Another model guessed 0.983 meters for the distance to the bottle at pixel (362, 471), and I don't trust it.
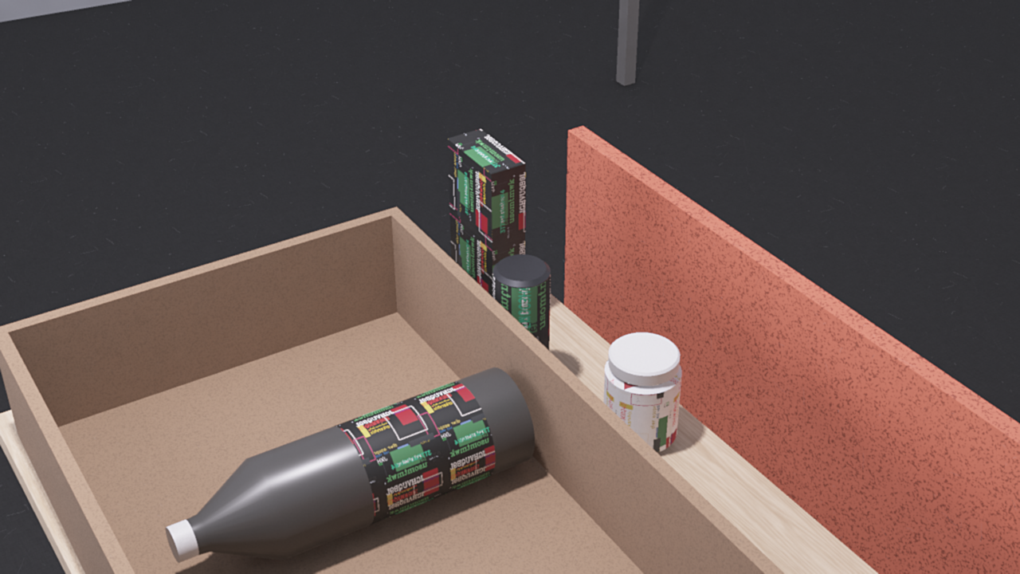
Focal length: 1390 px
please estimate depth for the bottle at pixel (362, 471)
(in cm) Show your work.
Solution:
Actual size ≈ 8.6 cm
Edge pixels: (330, 427), (367, 525)
Apparent size = √((367 - 330)² + (525 - 427)²) = 105 px
Depth = focal length · actual size / apparent size = 1390 · 8.6 / 105 = 113.8 cm
